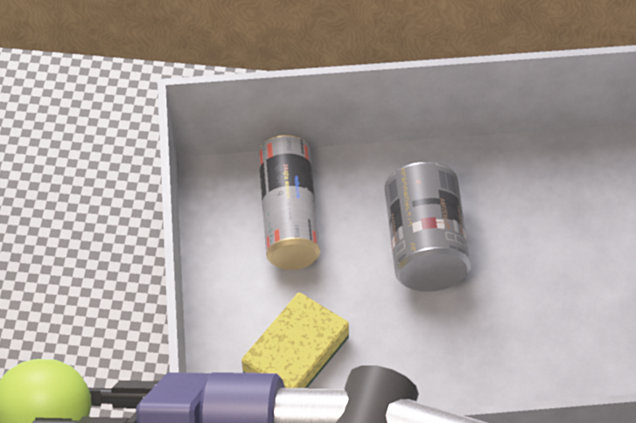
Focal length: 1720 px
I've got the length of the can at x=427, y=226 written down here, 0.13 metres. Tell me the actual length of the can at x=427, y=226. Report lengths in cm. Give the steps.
Physical span ≈ 13.0 cm (as stated)
There's nothing to calculate: the length is 13.0 cm.
